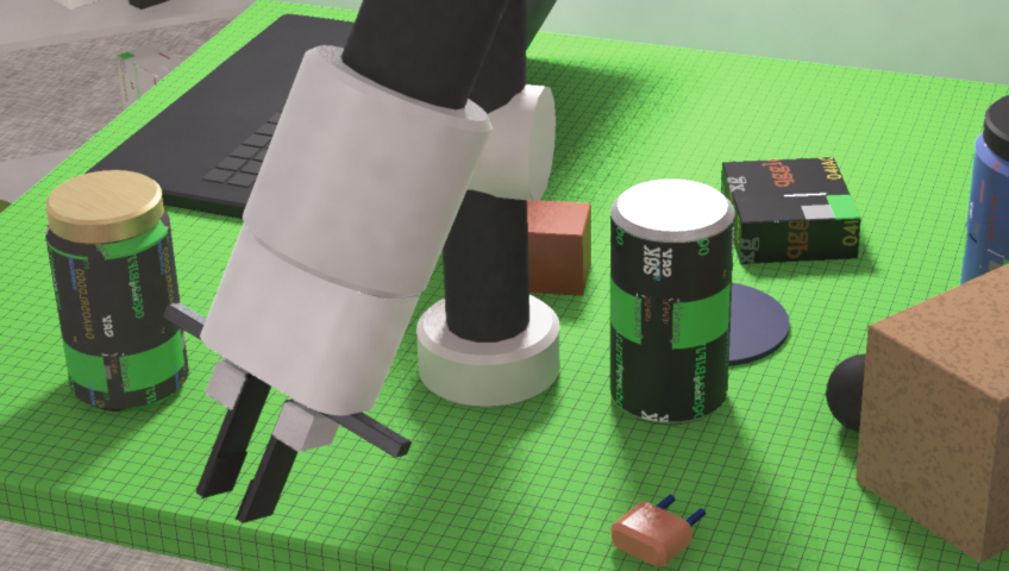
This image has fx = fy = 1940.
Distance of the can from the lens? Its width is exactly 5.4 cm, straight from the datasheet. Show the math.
Actual span ≈ 5.4 cm (as stated)
Endpoints: (610, 302), (731, 302)
Span in pixels = 731 − 610 = 121 px
Depth = focal length × actual span / span in pixels = 1940 × 5.4 / 121 = 86.6 cm
